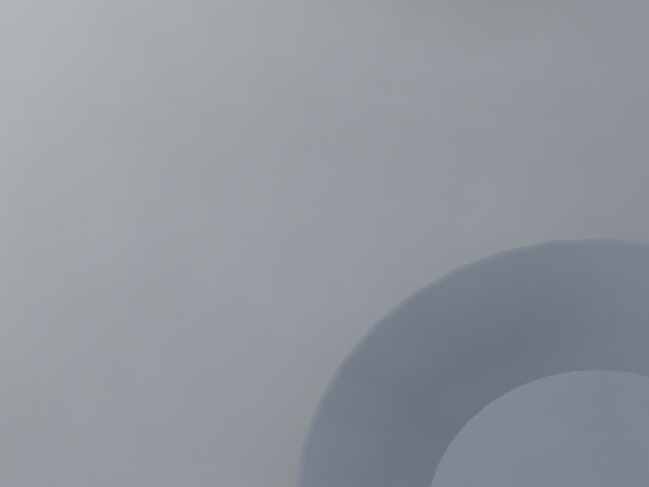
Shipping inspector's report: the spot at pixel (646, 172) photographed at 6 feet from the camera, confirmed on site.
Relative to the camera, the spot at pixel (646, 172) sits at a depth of 6 feet.
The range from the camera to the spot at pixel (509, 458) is 6 feet.
